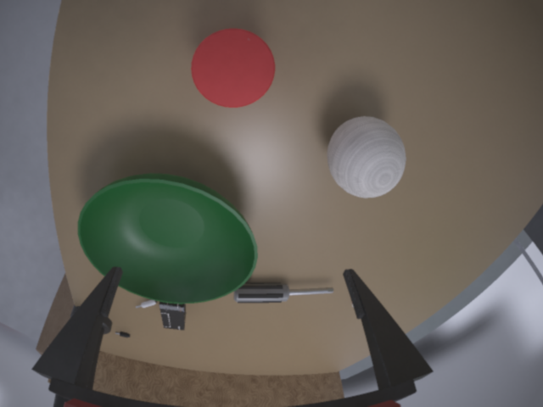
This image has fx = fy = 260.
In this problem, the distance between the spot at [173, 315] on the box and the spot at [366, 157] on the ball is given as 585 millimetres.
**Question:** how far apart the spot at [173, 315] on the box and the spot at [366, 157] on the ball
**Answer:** 585 millimetres

